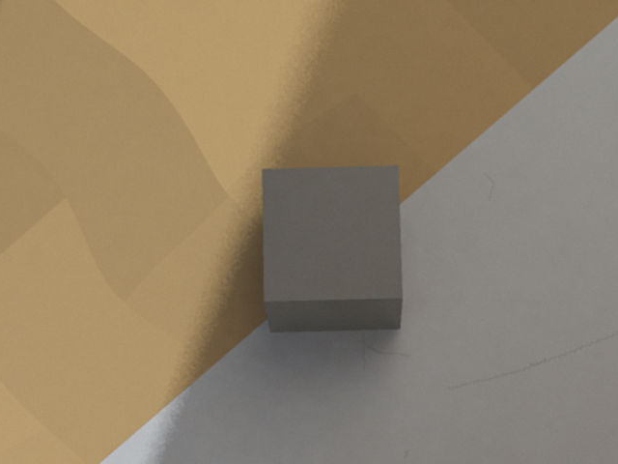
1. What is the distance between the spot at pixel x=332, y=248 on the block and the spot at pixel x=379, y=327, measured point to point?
1.7 in
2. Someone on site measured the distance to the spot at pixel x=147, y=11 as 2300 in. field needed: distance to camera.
2300 in can't be right. It looks like about 26.7 in.
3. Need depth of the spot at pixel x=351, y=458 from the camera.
25 in
